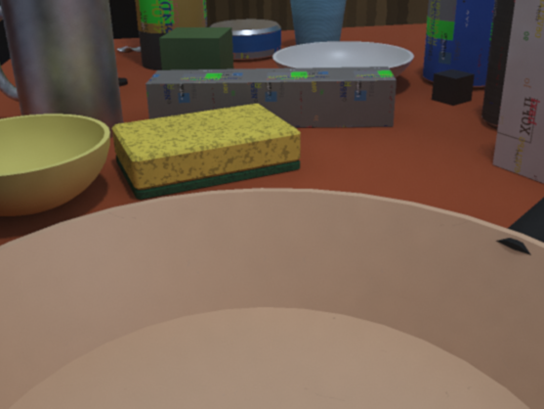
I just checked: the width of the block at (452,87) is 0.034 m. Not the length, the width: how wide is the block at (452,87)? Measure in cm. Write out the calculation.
True span: about 3.4 cm (from the question)
No estimate is needed, so the answer is 3.4 cm.
